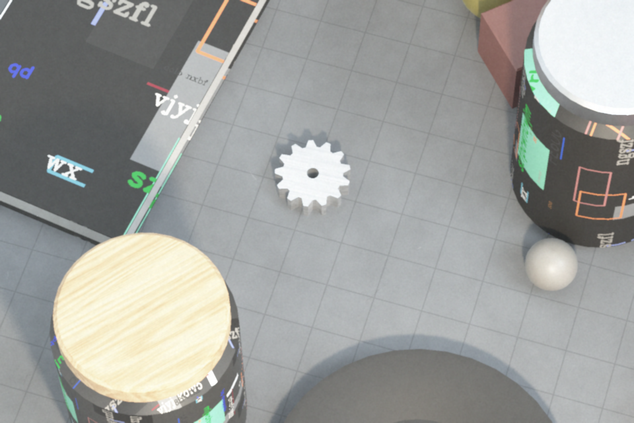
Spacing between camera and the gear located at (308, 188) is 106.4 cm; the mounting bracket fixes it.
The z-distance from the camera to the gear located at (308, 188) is 106.4 cm.
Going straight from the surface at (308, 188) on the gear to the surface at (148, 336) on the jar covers 16.2 cm.
